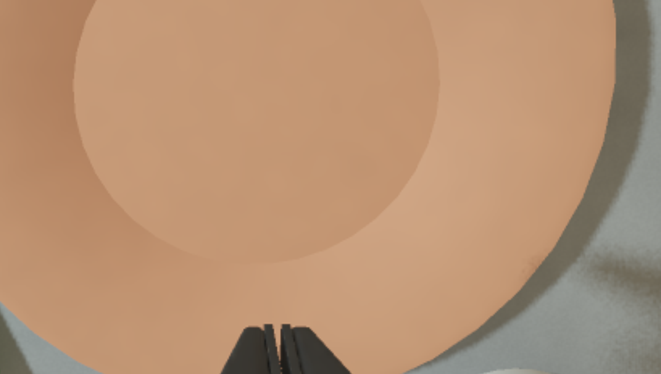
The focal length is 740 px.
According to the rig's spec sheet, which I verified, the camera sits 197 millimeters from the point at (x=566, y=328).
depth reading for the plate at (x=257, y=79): 159 millimeters.
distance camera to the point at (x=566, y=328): 197 millimeters.
